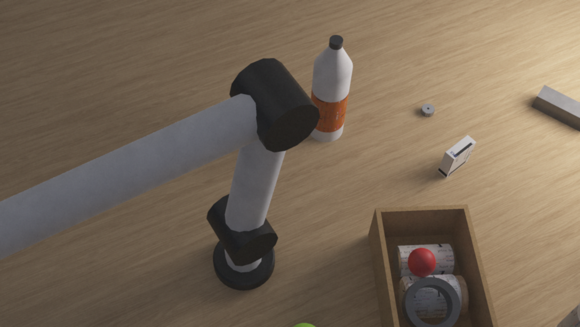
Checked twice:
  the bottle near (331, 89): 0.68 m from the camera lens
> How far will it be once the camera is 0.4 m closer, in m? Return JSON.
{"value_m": 0.28}
